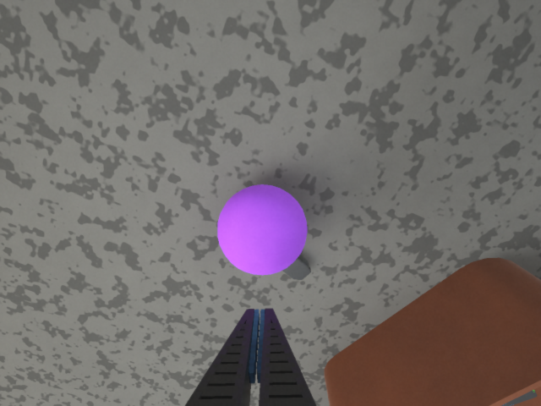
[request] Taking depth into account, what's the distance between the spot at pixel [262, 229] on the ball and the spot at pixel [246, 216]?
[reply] 1.1 cm
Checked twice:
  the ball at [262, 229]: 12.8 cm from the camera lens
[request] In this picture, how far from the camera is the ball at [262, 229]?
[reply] 12.8 cm
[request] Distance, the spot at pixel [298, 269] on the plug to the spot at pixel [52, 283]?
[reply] 21.2 cm
